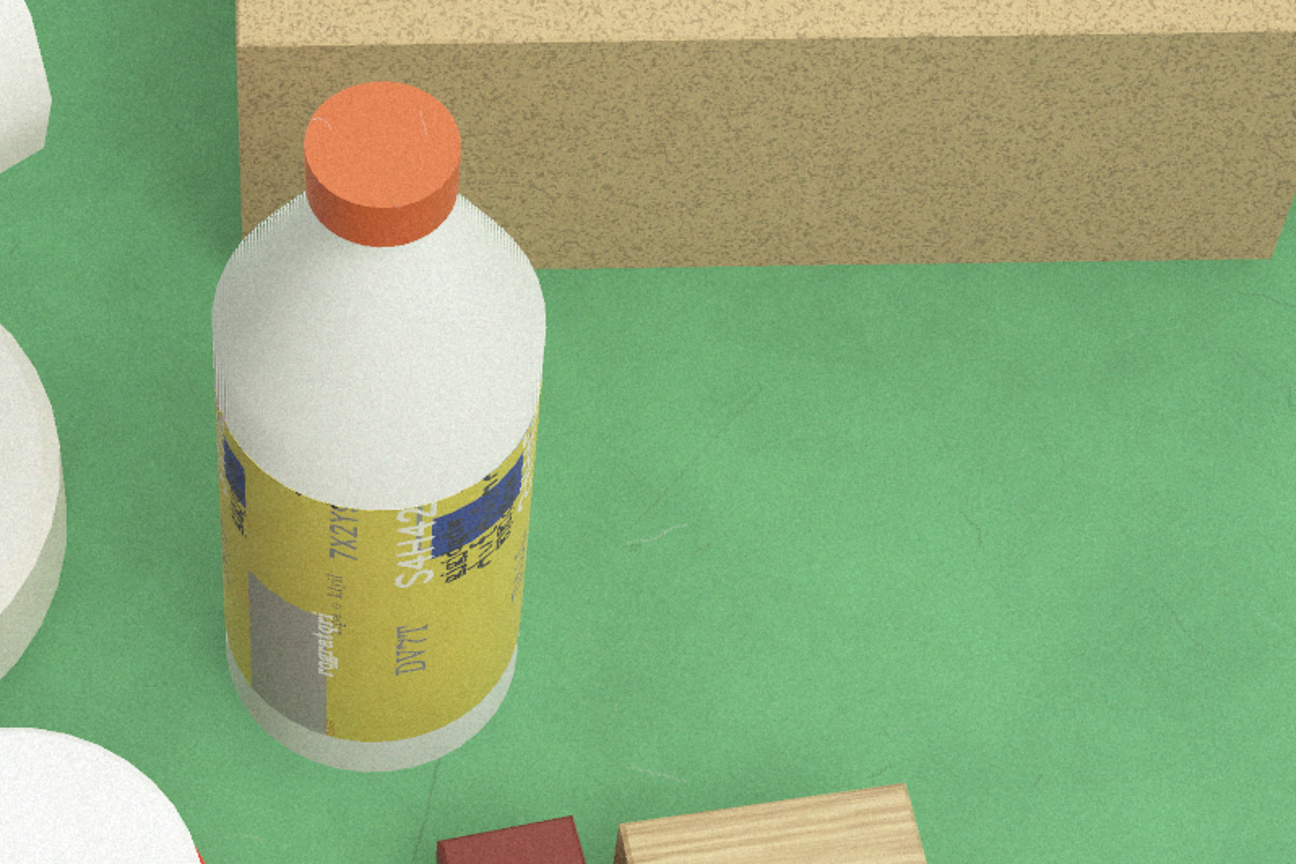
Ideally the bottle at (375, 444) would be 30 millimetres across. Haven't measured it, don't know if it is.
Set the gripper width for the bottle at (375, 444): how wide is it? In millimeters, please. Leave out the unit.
66
